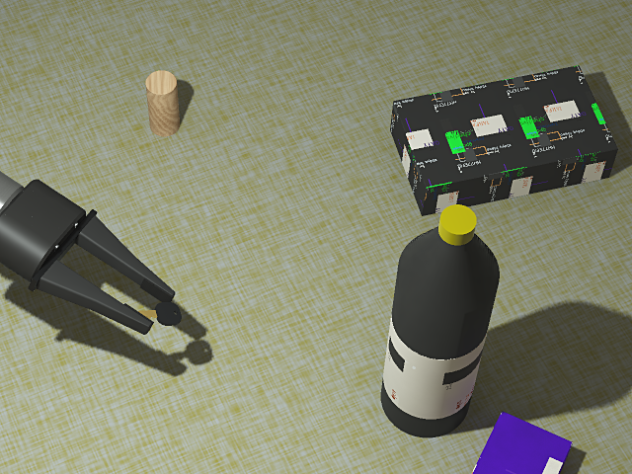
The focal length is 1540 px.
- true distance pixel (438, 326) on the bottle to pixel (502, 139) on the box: 37 cm
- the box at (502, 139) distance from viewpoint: 164 cm
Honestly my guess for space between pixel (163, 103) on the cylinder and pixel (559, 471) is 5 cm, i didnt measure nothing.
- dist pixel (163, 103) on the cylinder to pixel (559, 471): 57 cm
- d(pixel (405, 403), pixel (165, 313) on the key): 24 cm
